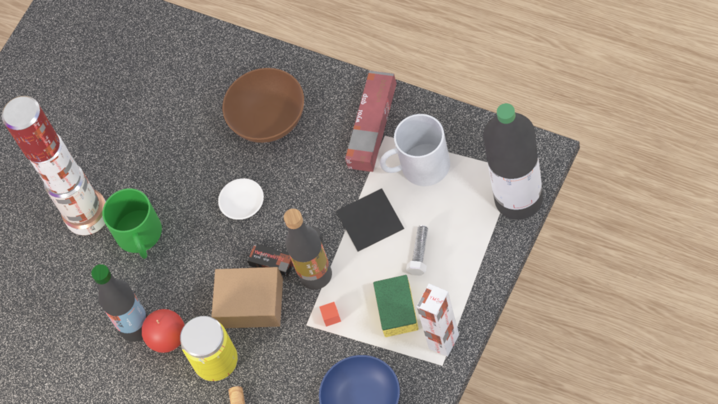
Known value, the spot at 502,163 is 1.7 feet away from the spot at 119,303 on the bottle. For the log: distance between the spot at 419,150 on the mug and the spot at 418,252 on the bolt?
about 0.5 feet
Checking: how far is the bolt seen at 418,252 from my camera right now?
about 7.6 feet
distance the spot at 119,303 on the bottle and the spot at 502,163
1.7 feet
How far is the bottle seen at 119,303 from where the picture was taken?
about 7.4 feet
